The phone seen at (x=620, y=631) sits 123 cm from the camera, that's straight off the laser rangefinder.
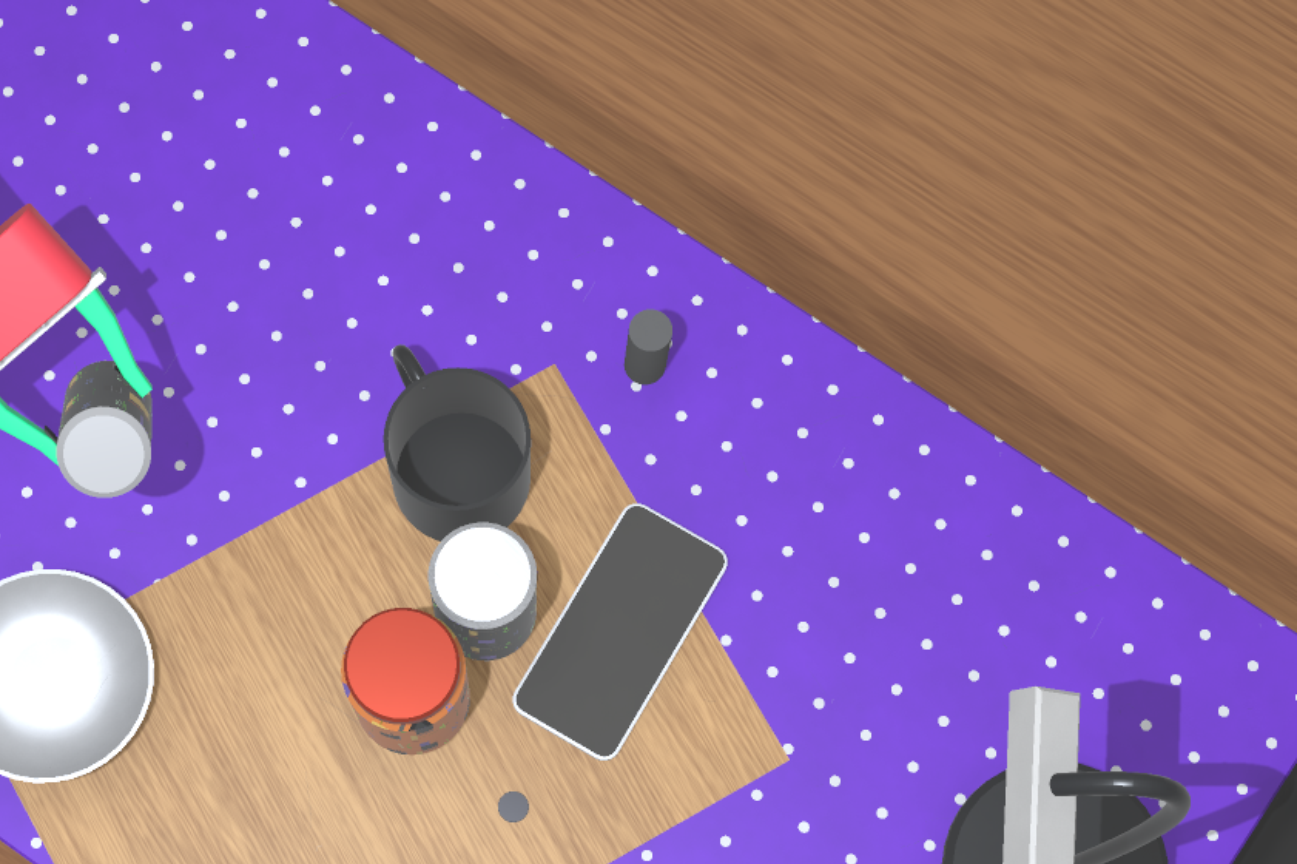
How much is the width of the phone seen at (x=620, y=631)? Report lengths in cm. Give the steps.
Distance from the camera = 123.0 cm (given)
Edges: (569, 601), (670, 661)
Span in pixels = √((670 − 569)² + (661 − 601)²) = 117 px
Focal length ≈ 2370 px
True span = distance from the camera × span in pixels / focal length = 123.0 × 117 / 2370 = 6.1 cm
